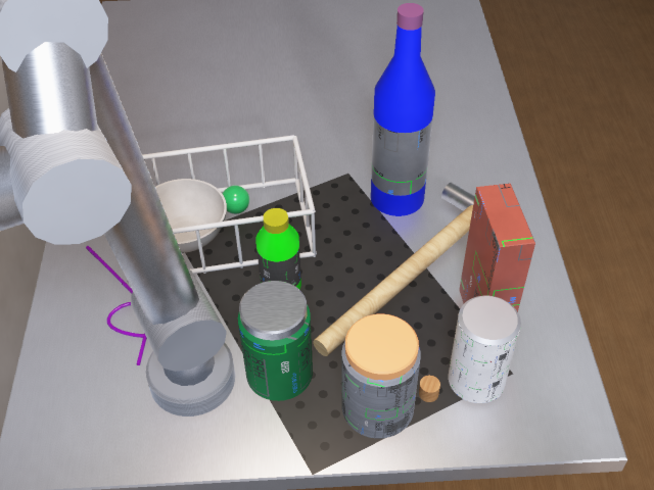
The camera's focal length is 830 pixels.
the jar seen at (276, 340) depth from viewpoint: 871 mm
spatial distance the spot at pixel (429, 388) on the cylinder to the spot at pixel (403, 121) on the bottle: 327 mm
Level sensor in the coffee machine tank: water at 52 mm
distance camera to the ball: 1131 mm
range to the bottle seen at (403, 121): 1029 mm
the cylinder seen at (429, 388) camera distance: 943 mm
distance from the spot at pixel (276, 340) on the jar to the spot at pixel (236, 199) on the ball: 314 mm
